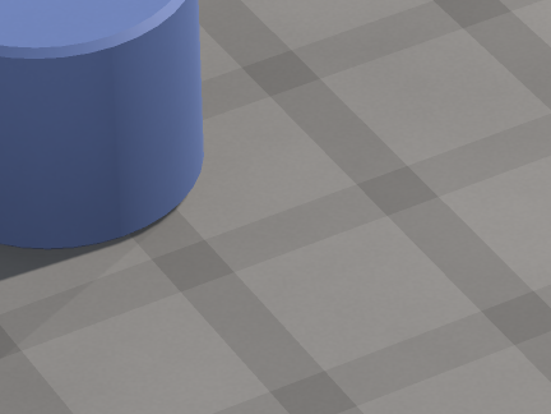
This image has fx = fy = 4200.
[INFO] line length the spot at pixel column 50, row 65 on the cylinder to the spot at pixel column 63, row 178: 0.022 m
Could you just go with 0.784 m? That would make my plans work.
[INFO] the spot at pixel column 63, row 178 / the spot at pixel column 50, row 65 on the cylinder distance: 0.022 m
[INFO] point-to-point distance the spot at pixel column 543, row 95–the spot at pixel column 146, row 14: 0.083 m
